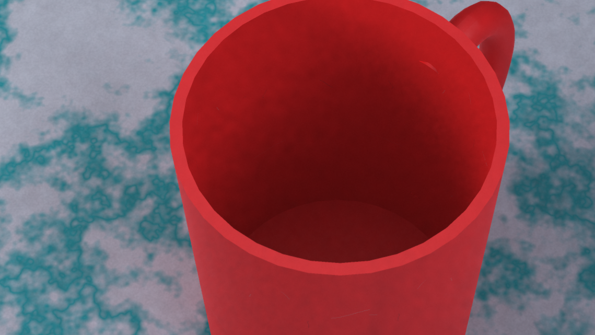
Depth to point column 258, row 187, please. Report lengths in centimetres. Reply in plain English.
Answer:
Point column 258, row 187 sits about 37.8 cm away.
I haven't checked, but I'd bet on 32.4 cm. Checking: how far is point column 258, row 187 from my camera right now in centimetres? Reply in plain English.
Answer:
It's 37.8 cm away.
